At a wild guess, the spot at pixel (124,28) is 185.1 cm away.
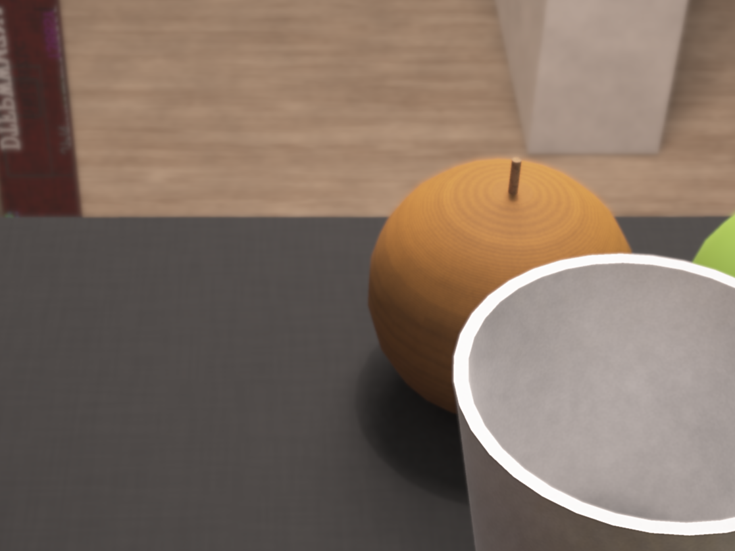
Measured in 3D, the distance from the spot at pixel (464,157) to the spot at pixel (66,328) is 144 cm.
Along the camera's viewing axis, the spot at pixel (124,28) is 205.8 cm out.
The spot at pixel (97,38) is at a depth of 203.8 cm.
